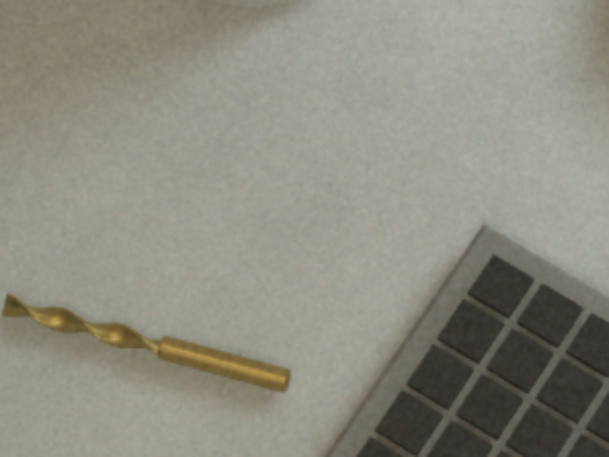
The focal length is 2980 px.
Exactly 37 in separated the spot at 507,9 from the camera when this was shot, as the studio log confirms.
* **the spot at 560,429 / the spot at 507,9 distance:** 5.8 in
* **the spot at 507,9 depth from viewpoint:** 37 in
